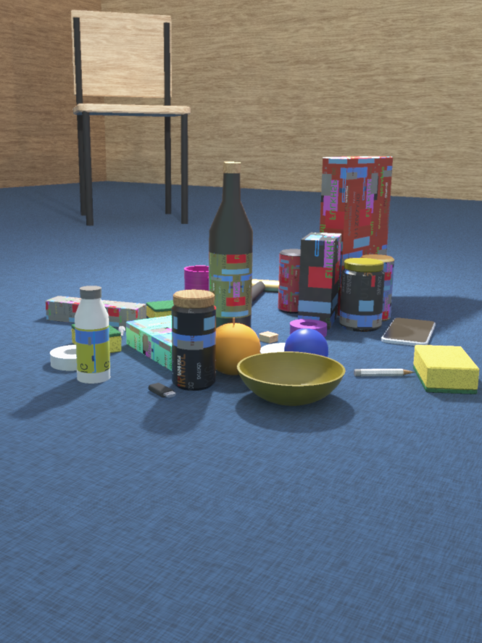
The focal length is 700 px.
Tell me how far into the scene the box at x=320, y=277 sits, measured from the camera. about 127.5 cm
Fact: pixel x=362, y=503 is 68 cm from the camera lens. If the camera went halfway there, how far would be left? 34 cm
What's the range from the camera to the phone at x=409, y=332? about 125.6 cm
